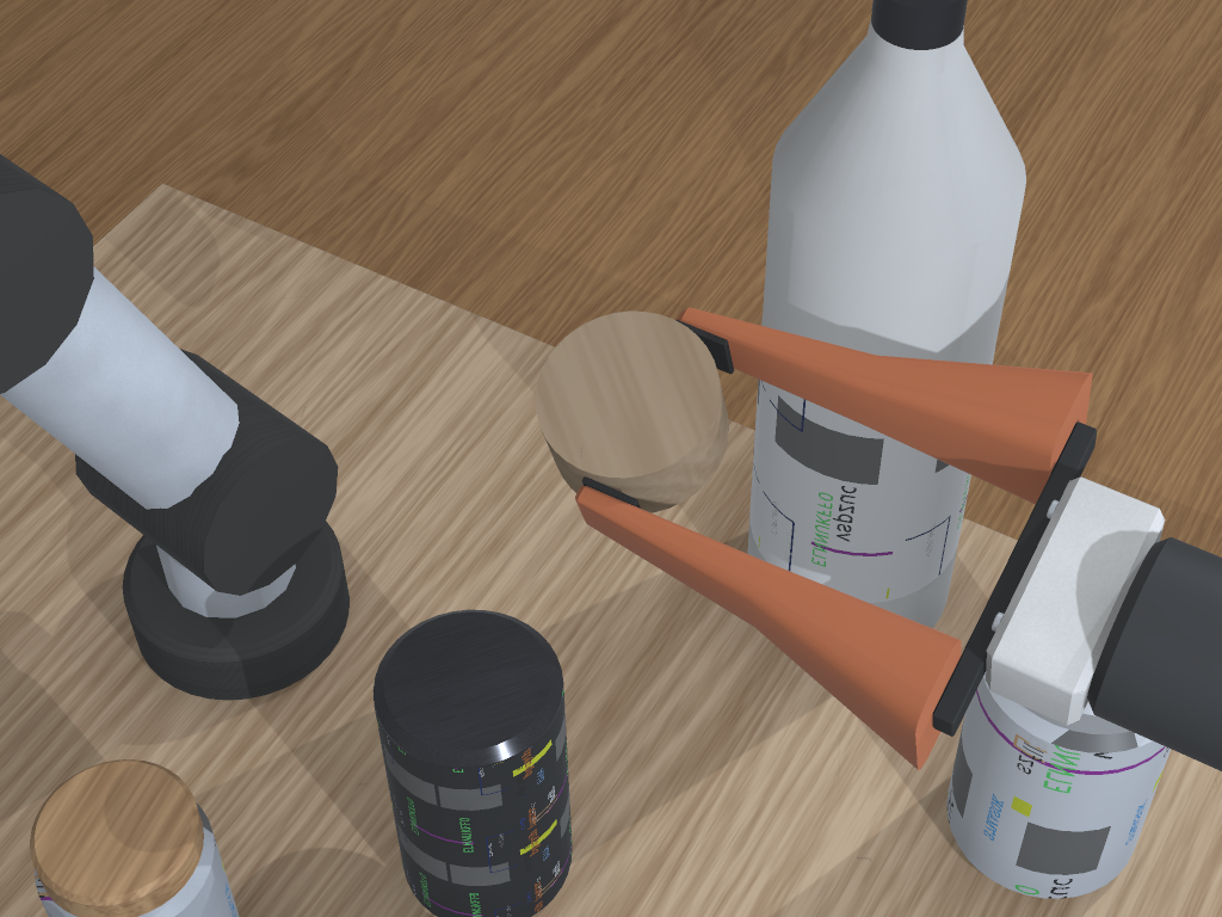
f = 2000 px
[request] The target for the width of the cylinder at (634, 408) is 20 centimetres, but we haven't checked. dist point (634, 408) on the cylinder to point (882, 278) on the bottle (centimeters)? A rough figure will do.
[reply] About 17 centimetres, straight-line.
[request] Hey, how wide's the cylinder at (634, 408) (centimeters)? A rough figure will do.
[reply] 5 centimetres, roughly.
